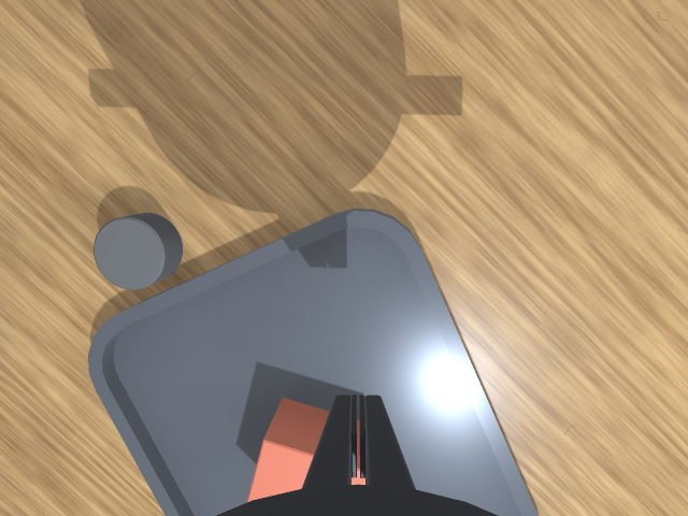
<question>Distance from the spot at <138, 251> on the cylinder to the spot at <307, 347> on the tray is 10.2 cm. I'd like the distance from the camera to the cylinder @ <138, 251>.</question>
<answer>The distance from the camera to the cylinder @ <138, 251> is 24.5 cm.</answer>
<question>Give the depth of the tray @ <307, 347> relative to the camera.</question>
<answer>The scene depth at the tray @ <307, 347> is 26.8 cm.</answer>
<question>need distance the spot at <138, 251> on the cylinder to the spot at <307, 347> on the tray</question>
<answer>A string stretched from the spot at <138, 251> on the cylinder to the spot at <307, 347> on the tray would measure 10.2 cm.</answer>
